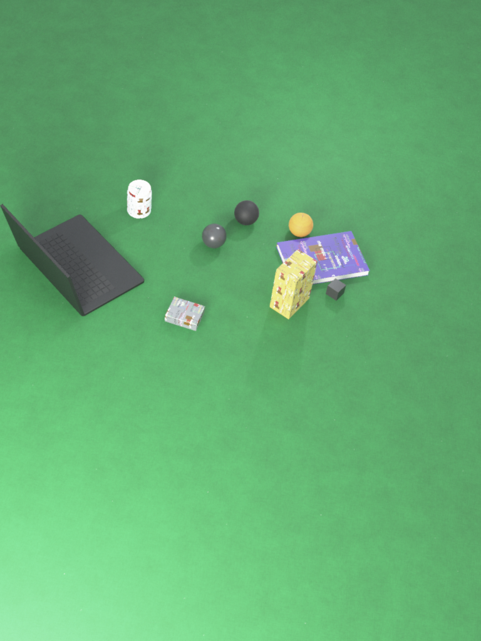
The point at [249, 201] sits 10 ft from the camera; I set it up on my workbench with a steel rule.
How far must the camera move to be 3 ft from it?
7 ft.
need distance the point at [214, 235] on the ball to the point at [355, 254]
1.3 ft.
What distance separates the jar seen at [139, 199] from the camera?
9.8 ft.
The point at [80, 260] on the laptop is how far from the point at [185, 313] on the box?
1.1 ft.
